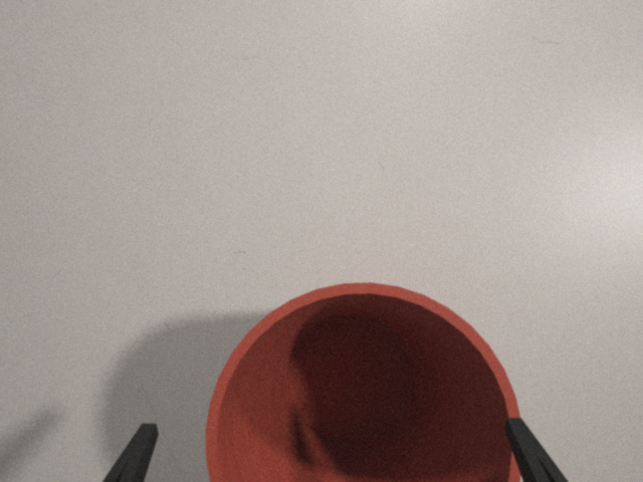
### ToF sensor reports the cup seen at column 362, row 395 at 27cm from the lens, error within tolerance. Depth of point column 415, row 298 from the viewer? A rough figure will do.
17cm.

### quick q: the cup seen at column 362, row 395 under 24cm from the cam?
no

